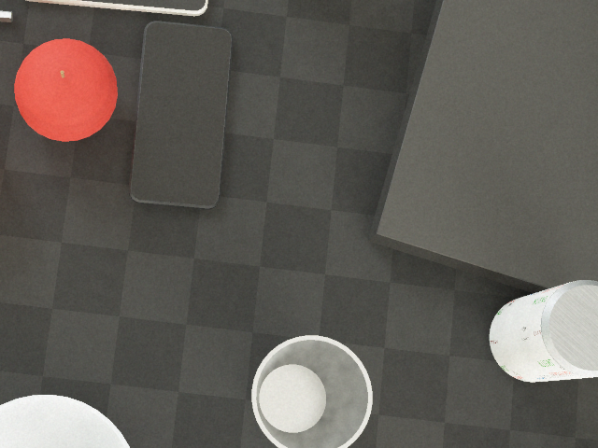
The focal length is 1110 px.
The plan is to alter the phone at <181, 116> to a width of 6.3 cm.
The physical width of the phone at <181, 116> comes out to 7 cm.
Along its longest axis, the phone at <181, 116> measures 14.7 cm.
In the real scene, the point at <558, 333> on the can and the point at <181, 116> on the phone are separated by 32.7 cm, point to point.
